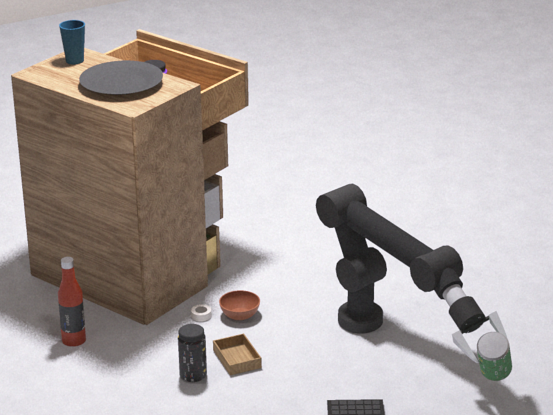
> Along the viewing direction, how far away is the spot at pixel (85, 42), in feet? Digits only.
18.4
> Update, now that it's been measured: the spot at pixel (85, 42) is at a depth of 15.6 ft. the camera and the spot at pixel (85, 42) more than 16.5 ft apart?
no
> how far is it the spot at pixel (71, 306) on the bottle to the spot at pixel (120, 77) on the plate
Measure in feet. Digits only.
1.6
